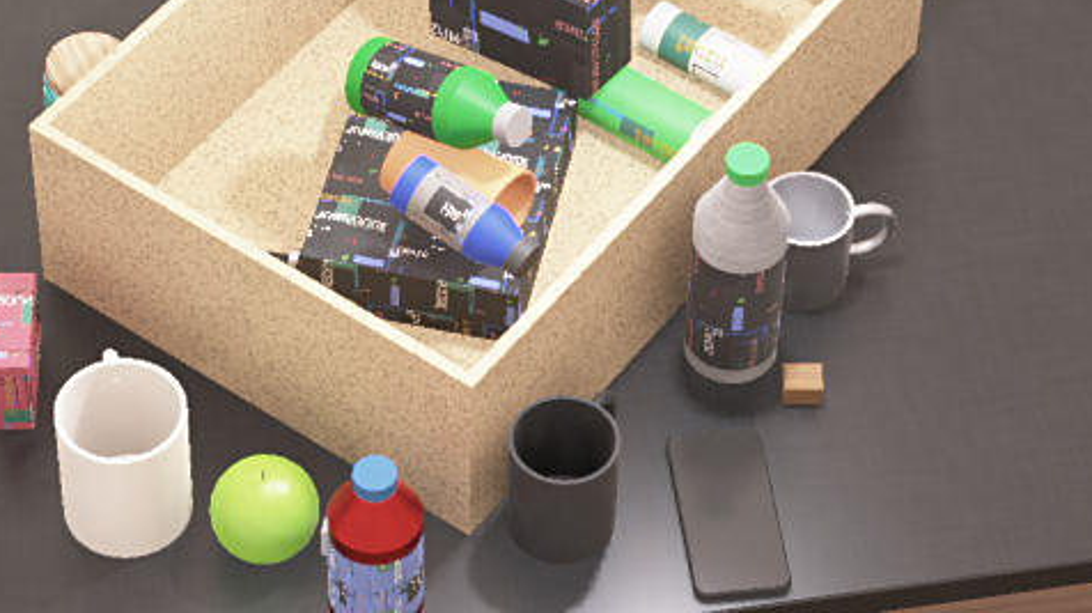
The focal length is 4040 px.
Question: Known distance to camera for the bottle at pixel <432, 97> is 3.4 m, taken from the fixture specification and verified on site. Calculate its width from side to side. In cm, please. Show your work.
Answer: Depth ≈ 340.0 cm (given)
Endpoints: (426, 135), (452, 59)
Size in the image = √((452 - 426)² + (135 - 59)²) = 80 px
Physical size = depth × size in the image / focal length = 340.0 × 80 / 4040 = 6.7 cm
